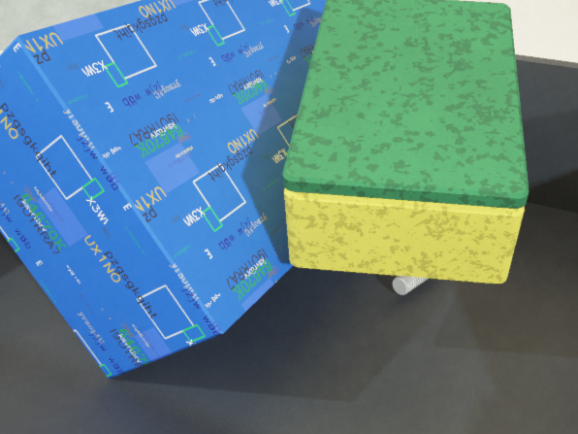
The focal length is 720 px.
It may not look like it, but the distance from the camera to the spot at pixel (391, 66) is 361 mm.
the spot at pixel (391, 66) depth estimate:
361 mm
